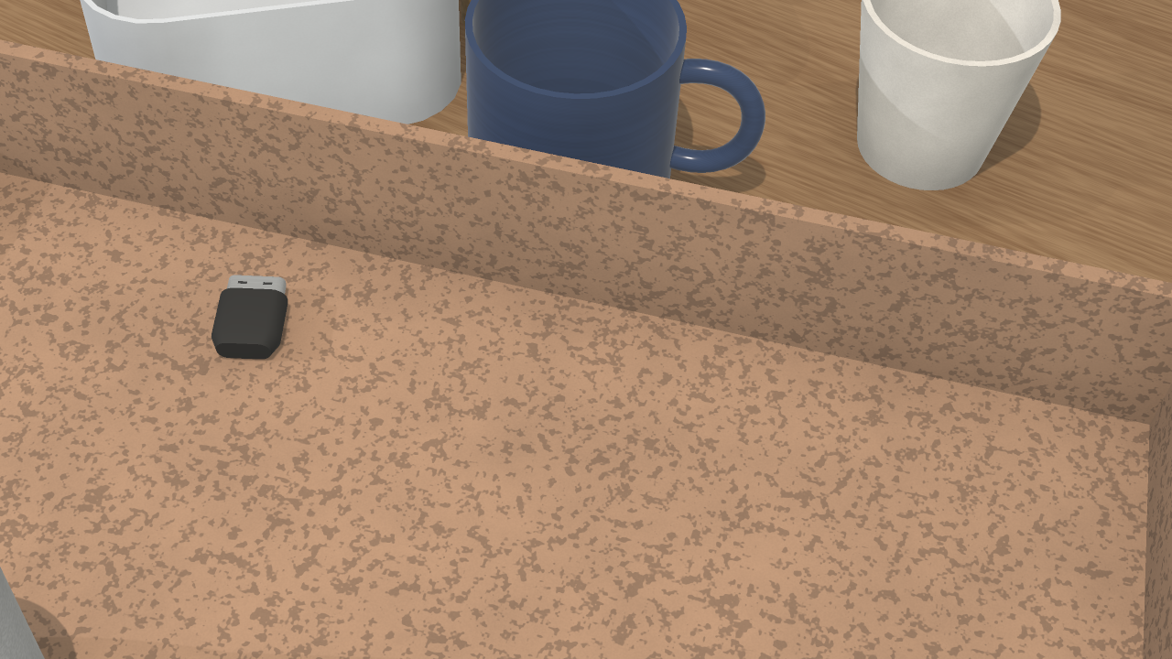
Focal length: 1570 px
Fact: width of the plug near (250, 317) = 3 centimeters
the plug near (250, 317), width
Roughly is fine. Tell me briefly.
Measured across, the plug near (250, 317) comes to 3 centimeters.

